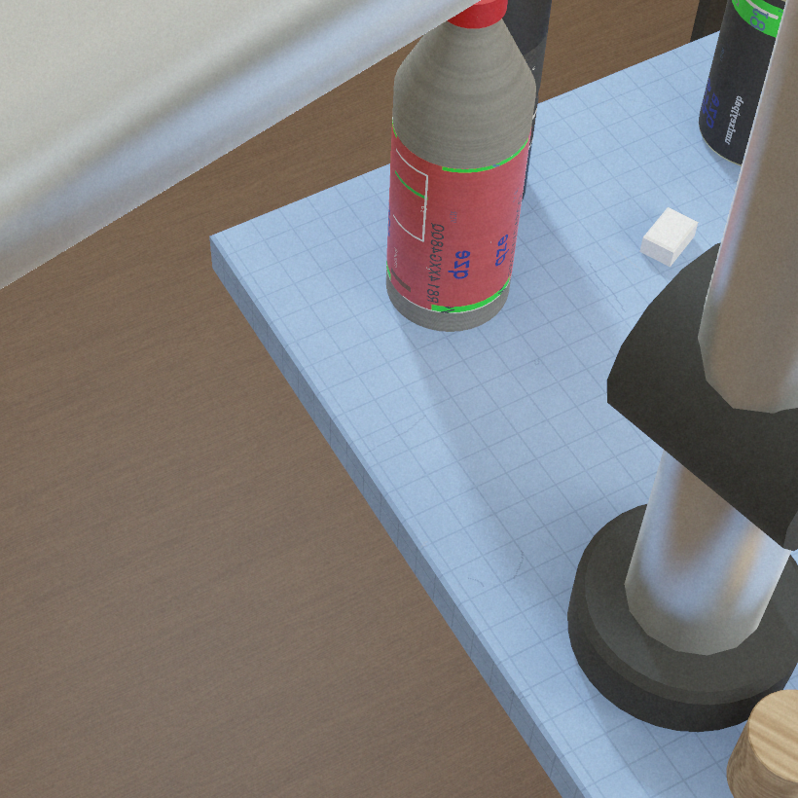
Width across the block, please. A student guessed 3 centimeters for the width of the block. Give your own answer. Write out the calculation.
Distance from the camera ≈ 86.9 cm
Opposite edges: (654, 225), (683, 249)
Size in pixels = √((683 - 654)² + (249 - 225)²) = 38 px
Focal length ≈ 1660 px
Real size = distance from the camera · size in pixels / focal length = 86.9 · 38 / 1660 = 2.0 cm
